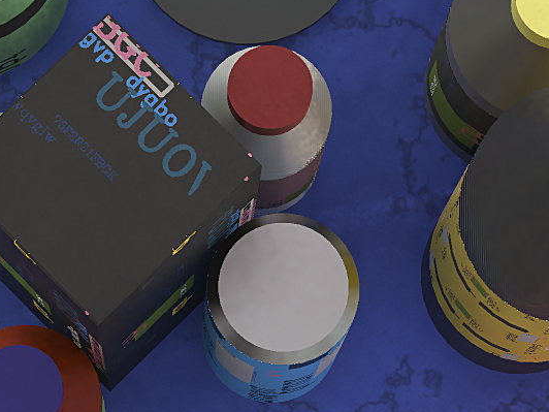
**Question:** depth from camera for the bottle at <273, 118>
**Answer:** 101.2 centimeters

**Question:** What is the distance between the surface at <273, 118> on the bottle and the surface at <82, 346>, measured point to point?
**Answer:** 11.5 centimeters

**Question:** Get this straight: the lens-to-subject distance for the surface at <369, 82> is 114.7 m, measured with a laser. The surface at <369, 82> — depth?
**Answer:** 114.7 m can't be right. It looks like about 114.7 centimeters.

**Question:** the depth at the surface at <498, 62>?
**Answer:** 102.6 centimeters

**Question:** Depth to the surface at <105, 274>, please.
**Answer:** 92.9 centimeters

